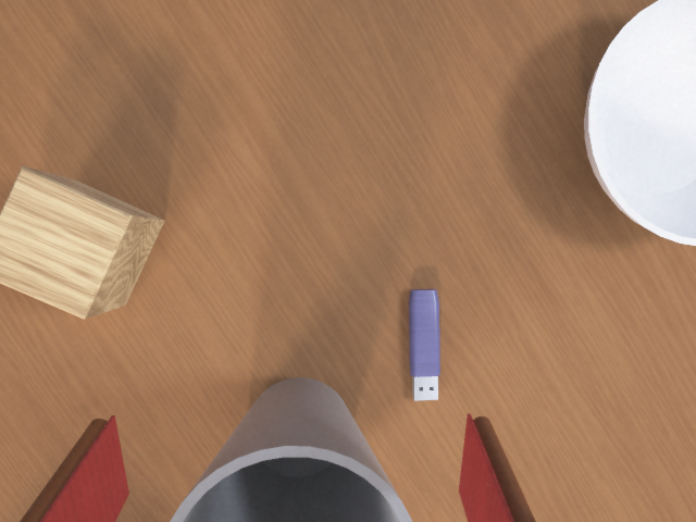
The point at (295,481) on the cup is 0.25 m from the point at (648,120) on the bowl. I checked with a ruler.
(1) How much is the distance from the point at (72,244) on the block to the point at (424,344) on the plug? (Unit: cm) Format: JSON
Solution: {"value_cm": 15.9}
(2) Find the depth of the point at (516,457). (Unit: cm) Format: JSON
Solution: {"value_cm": 25.2}
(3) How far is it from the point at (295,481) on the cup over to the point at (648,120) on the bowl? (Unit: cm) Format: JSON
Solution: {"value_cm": 25}
